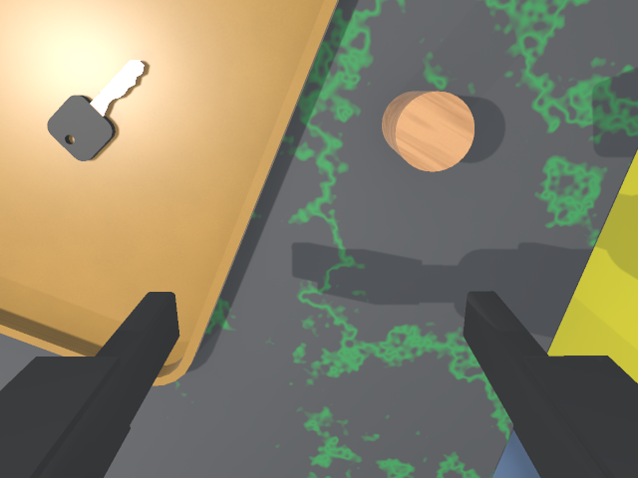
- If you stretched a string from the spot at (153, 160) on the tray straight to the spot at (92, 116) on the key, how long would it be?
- Around 1.1 inches.
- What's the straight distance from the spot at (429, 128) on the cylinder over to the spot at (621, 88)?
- 3.8 inches or so.
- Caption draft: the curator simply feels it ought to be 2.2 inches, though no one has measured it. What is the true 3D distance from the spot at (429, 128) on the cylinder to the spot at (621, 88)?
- My estimate is 3.8 inches.
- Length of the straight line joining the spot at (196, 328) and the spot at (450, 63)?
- About 6.2 inches.
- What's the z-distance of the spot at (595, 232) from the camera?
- 8.3 inches, roughly.
